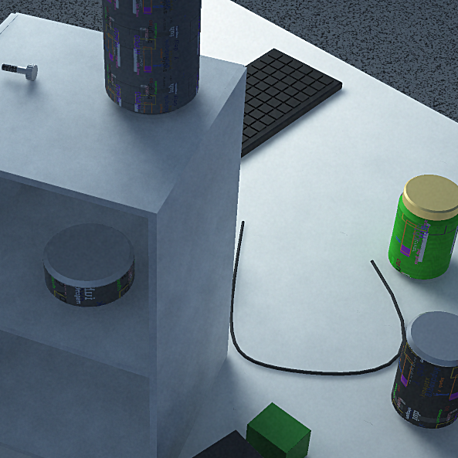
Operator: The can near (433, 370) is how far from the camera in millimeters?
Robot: 1072
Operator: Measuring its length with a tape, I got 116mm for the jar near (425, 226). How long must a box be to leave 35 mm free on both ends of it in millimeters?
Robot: 186
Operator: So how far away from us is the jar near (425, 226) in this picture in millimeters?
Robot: 1146
